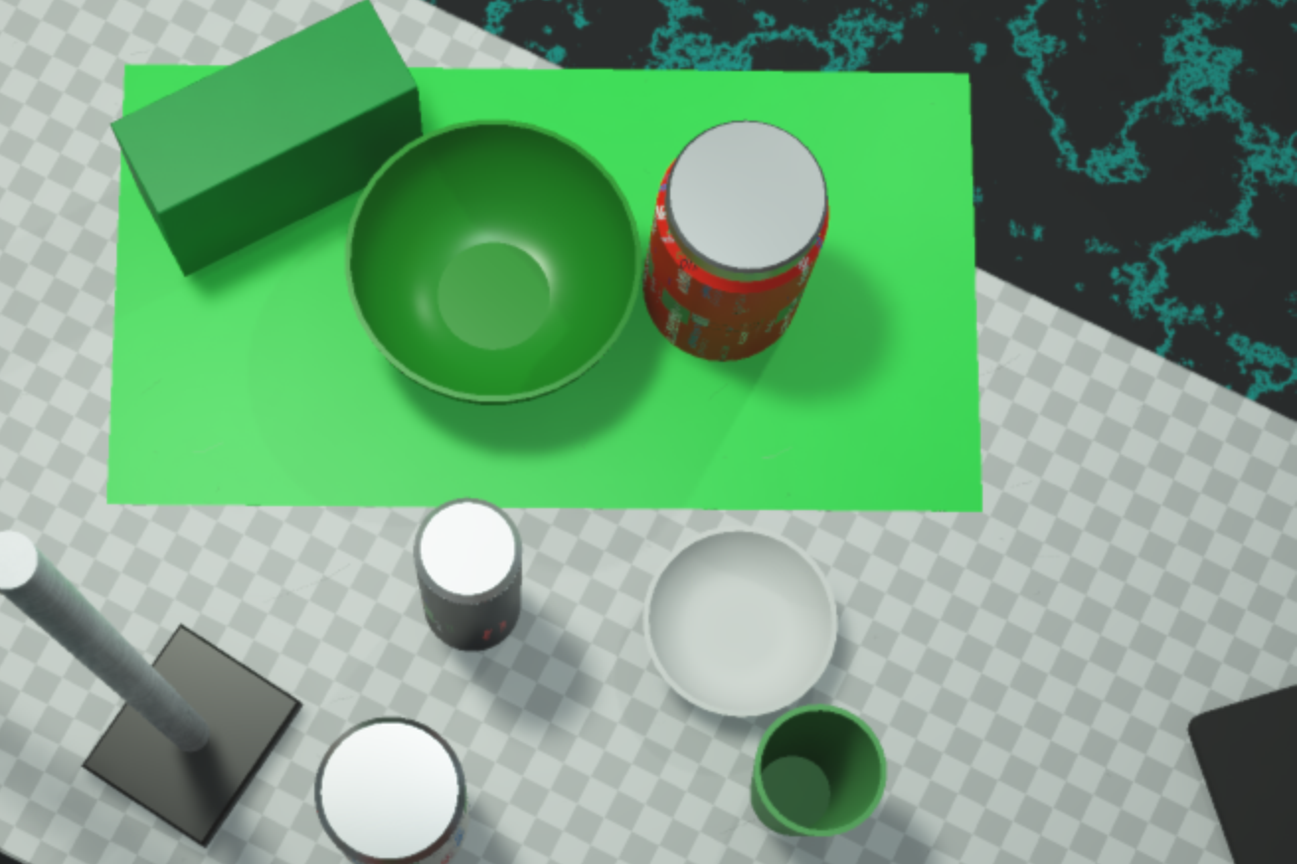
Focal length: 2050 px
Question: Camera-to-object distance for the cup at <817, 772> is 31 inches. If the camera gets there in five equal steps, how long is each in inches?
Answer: It works out to 6.2 inches.

